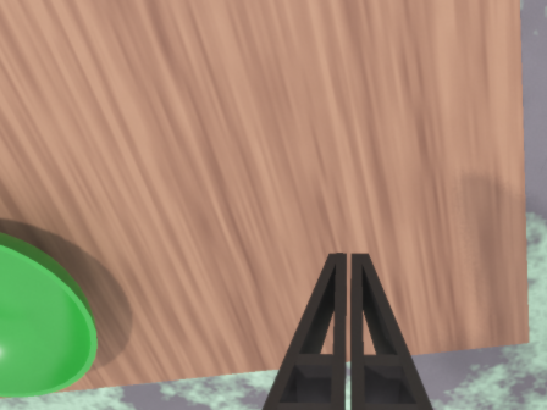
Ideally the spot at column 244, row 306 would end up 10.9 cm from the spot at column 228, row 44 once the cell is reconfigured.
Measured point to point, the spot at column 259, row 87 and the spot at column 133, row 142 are 6 cm apart.
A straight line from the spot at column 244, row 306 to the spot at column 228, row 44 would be 14 cm long.
